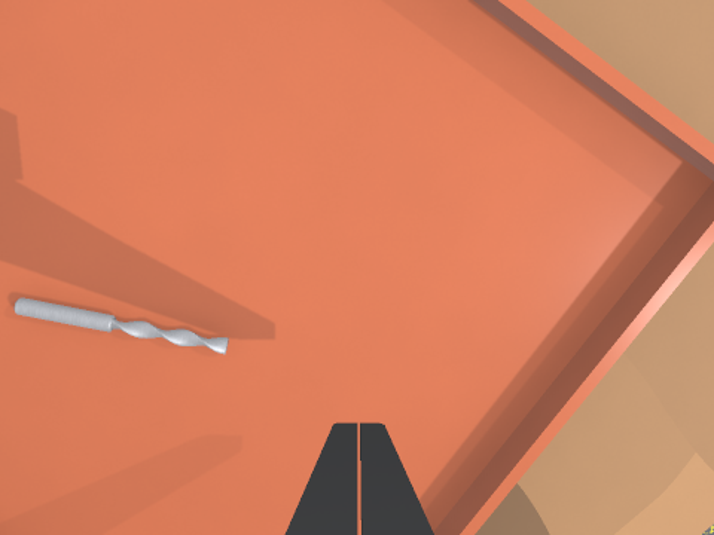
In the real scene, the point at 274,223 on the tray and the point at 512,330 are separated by 73 millimetres, point to point.
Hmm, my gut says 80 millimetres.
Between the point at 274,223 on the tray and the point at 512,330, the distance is 73 millimetres.
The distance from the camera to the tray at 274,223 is 160 millimetres.
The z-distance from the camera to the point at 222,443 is 175 millimetres.
